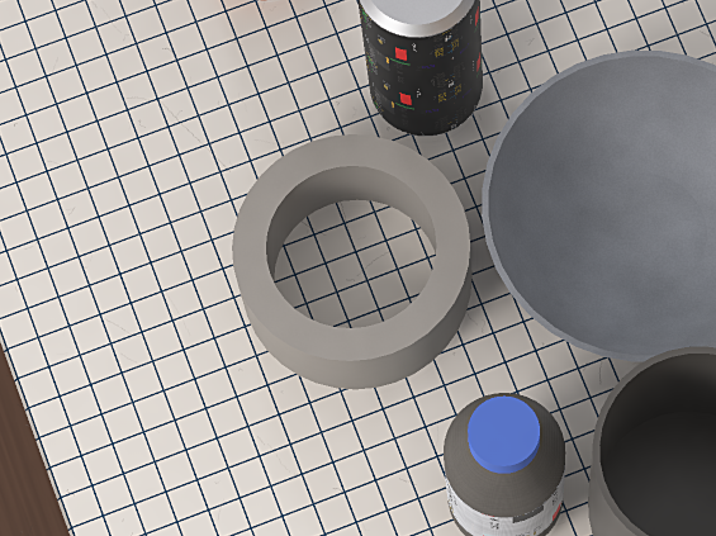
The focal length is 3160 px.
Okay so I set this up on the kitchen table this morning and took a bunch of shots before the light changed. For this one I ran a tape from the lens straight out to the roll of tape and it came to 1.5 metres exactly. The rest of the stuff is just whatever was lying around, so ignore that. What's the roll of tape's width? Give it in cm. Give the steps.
Depth: about 150.0 cm (from the question)
Edges: (235, 272), (470, 251)
Apparent size = sqrt((470 - 235)^2 + (272 - 251)^2) = 236 px
Actual size = depth * apparent size / focal length = 150.0 * 236 / 3160 = 11.2 cm
